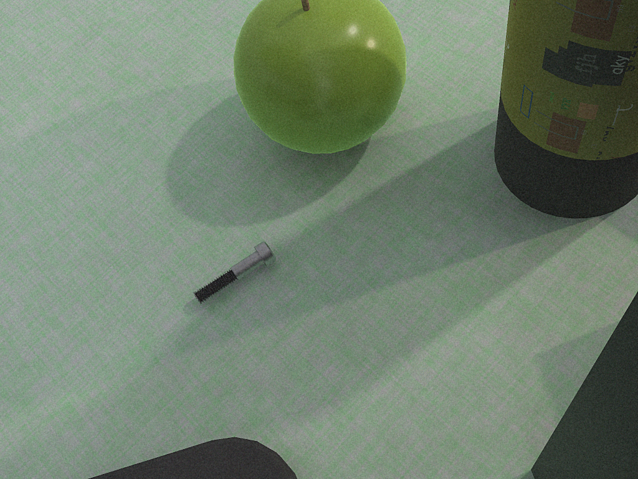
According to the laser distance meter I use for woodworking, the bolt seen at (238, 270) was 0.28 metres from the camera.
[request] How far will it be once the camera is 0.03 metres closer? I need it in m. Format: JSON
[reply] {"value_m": 0.25}
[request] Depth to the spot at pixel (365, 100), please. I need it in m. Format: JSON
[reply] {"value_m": 0.265}
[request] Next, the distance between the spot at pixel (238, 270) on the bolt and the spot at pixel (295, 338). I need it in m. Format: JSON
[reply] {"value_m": 0.035}
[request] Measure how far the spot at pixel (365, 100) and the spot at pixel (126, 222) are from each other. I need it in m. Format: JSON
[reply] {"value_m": 0.118}
